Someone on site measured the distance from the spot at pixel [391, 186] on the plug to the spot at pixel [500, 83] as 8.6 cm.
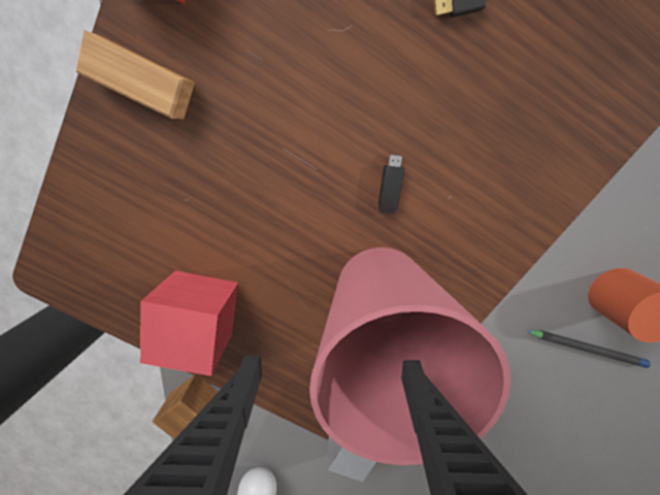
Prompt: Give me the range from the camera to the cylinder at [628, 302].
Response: 21.1 cm

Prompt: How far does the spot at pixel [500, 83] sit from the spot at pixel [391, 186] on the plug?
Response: 8.6 cm

